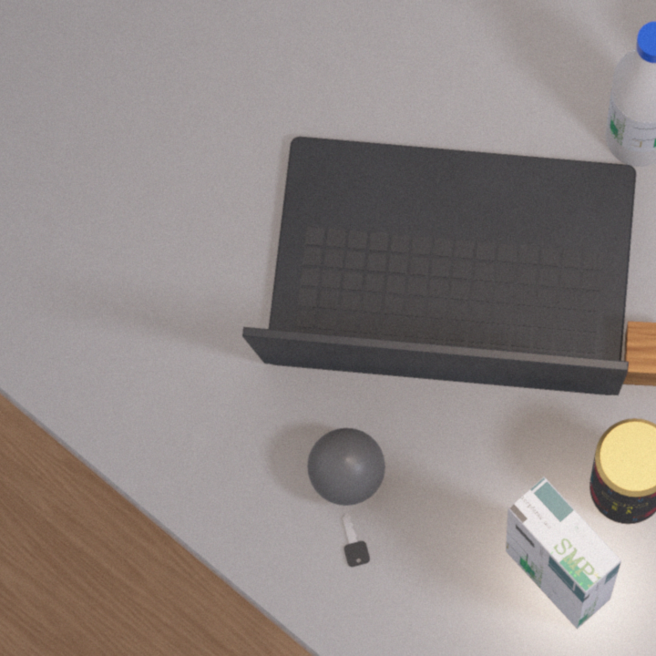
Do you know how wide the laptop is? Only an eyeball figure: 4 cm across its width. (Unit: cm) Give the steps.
Depth ≈ 231.7 cm
Endpoints: (278, 250), (627, 280)
Span in the image = sqrt((627 - 278)^2 + (280 - 250)^2) = 350 px
Focal length ≈ 2630 px
Actual span = depth * span in the image / focal length = 231.7 * 350 / 2630 = 30.8 cm
